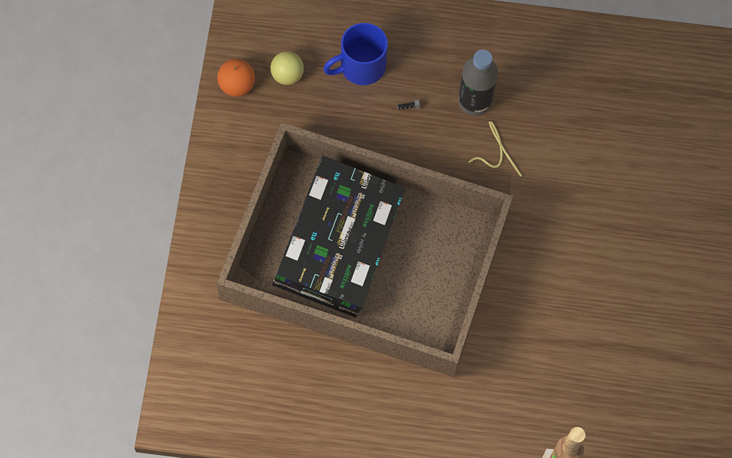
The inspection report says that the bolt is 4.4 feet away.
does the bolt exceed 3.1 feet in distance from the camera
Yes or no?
Yes
